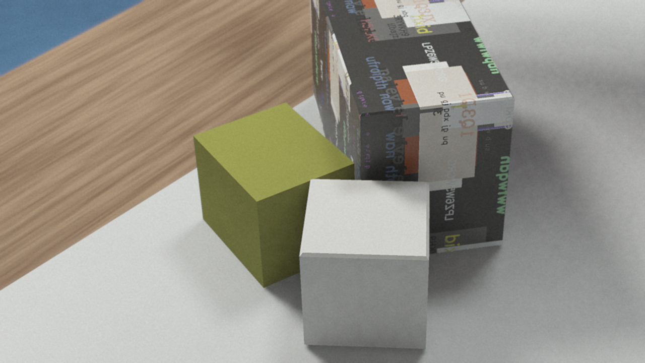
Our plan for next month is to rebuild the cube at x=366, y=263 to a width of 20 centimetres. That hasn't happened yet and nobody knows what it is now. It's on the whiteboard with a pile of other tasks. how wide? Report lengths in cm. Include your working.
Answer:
Distance ≈ 42.6 cm
Endpoints: (299, 262), (428, 265)
Size in pixels = √((428 - 299)² + (265 - 262)²) = 129 px
Focal length ≈ 1140 px
Real size = distance × size in pixels / focal length = 42.6 × 129 / 1140 = 4.8 cm
